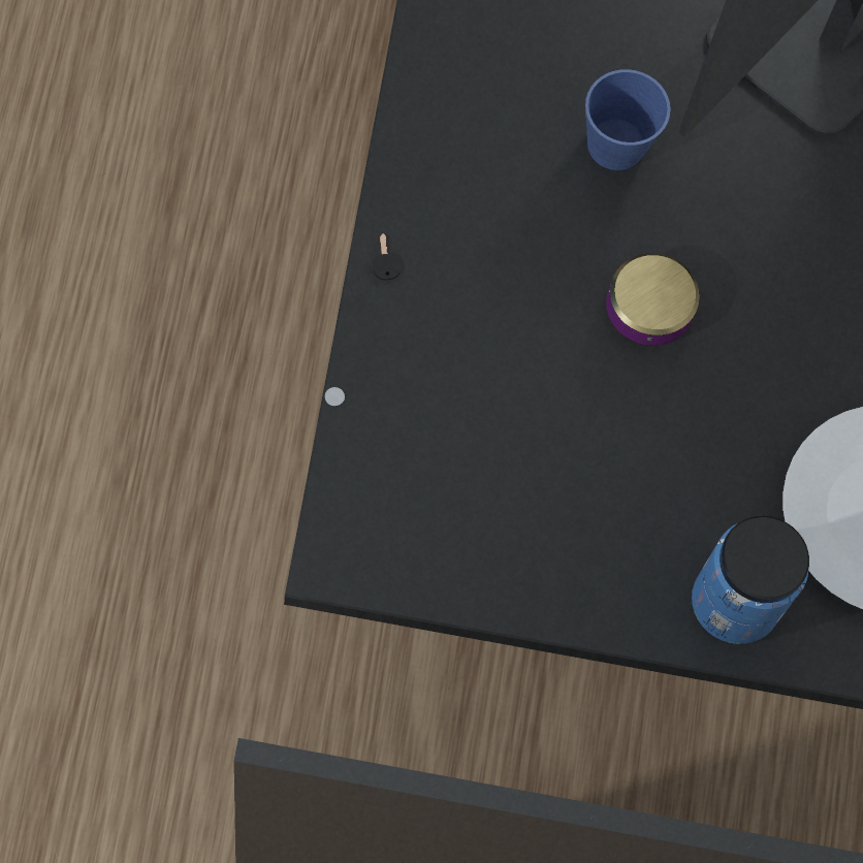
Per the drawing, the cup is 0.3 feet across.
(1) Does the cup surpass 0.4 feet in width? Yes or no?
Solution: no
